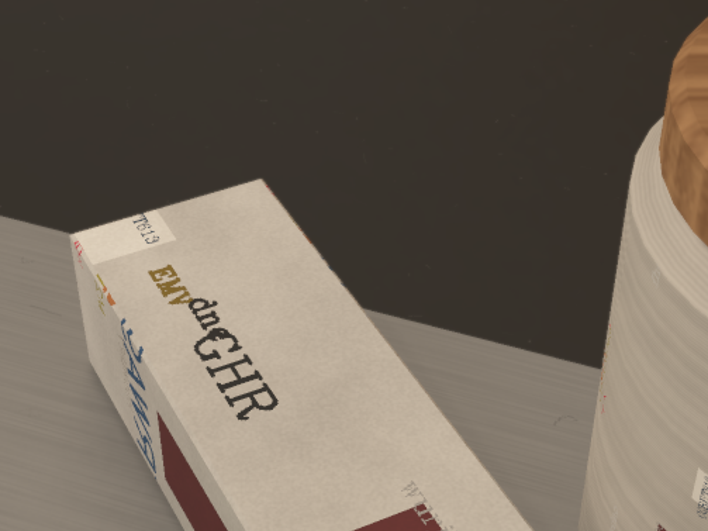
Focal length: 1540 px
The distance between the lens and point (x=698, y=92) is 8.7 inches.
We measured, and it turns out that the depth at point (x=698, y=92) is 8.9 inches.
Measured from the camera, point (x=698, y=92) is 8.9 inches away.
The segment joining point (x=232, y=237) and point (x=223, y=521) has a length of 2.9 inches.
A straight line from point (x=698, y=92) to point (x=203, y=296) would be 5.2 inches long.
